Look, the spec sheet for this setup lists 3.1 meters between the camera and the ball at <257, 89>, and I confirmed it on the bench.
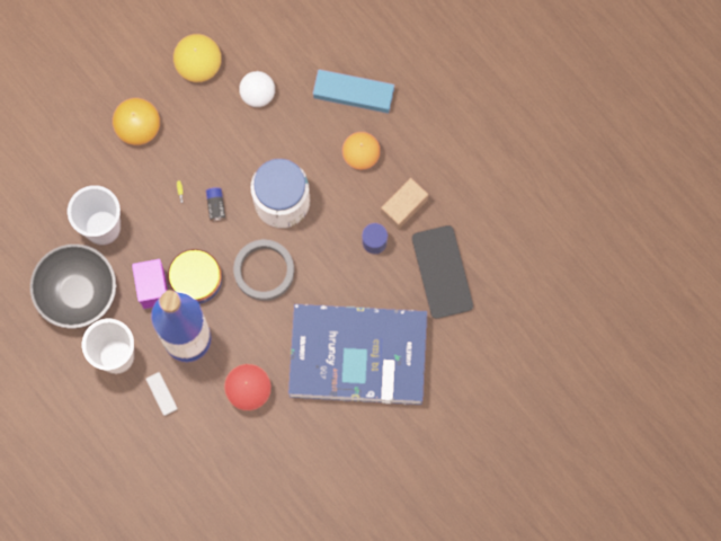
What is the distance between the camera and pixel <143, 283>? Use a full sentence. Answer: Seen from the camera, pixel <143, 283> lies at a depth of 3.02 meters.
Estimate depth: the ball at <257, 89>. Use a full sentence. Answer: The ball at <257, 89> is at a depth of 3.1 meters.
